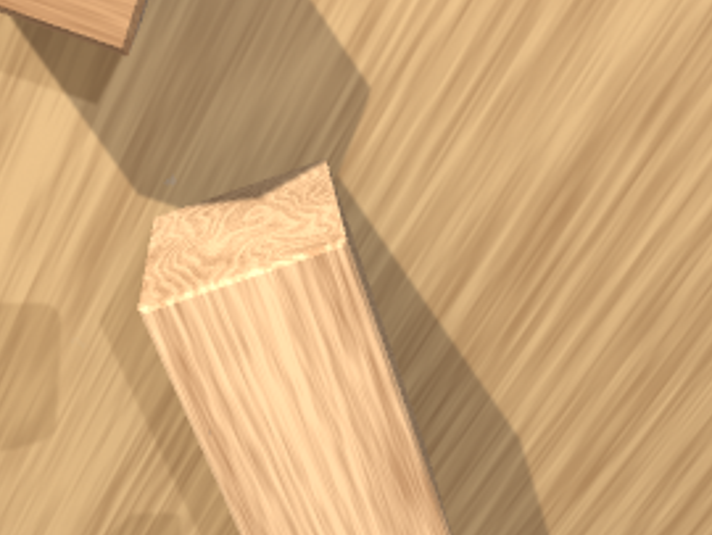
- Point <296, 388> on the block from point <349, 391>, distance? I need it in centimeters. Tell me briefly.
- approx 1 cm
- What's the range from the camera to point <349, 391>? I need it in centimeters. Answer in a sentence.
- I'd estimate 21.6 cm.
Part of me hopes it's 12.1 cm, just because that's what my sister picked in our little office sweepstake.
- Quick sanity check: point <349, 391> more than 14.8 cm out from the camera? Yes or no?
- yes
